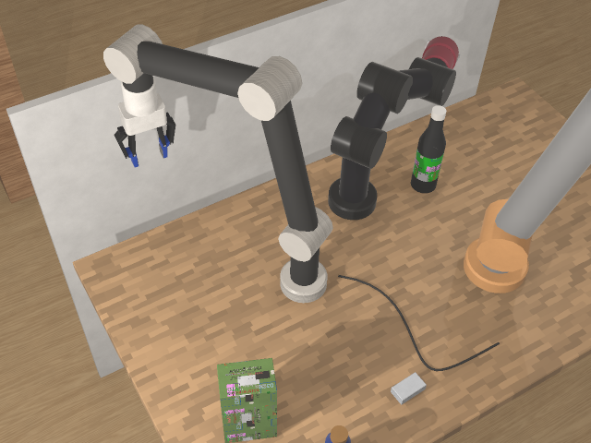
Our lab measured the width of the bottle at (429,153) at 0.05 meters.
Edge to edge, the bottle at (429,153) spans 0.05 meters.
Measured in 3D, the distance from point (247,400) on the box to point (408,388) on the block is 0.29 meters.
